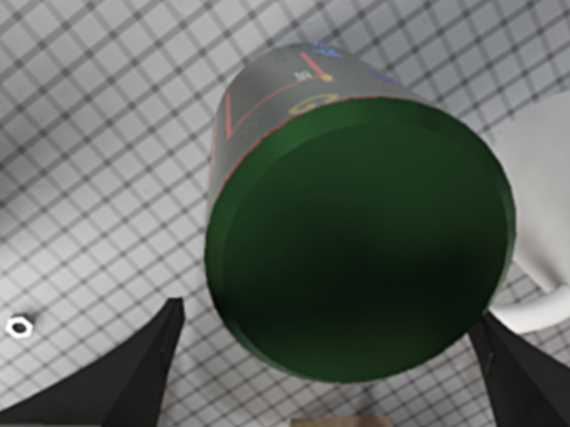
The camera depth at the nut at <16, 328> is 9.5 inches.
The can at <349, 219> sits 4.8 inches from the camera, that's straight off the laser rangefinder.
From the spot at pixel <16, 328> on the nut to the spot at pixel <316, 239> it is 7.4 inches.
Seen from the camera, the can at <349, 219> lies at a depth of 4.8 inches.
